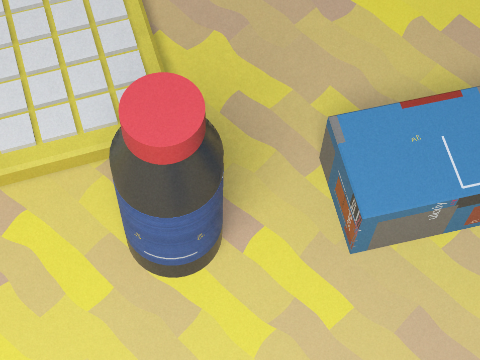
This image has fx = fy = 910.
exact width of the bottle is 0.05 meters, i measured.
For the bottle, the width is 0.05 meters.
